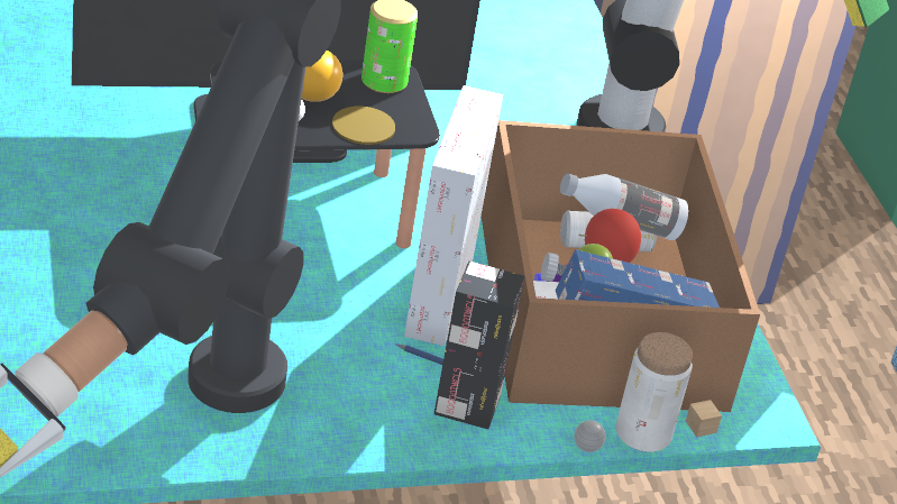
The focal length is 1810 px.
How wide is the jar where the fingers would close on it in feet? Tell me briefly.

roughly 0.2 feet

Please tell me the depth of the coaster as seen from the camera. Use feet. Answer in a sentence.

I'd say 8.1 feet.

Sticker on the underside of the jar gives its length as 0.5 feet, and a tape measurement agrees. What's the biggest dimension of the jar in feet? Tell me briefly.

0.5 feet end to end.

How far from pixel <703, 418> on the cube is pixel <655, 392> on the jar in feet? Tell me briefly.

0.4 feet

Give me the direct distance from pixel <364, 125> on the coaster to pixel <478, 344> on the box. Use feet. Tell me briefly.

1.3 feet

